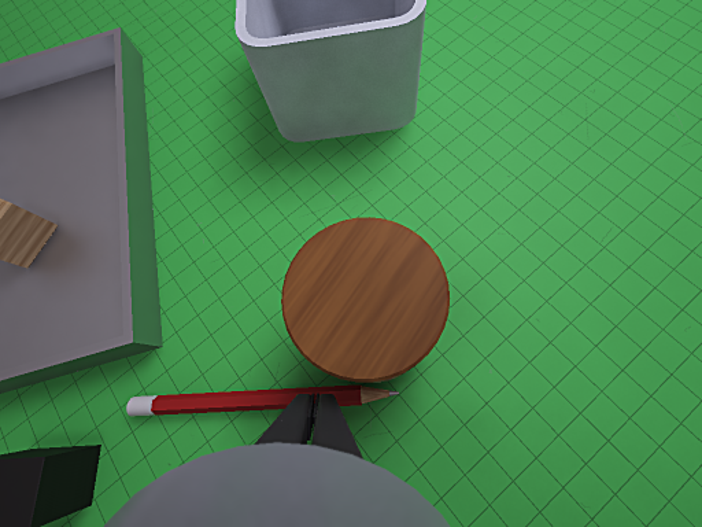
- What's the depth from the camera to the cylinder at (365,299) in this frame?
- ~12.2 centimetres.
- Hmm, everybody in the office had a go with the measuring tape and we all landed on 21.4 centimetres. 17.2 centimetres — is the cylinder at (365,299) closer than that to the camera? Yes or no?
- No.
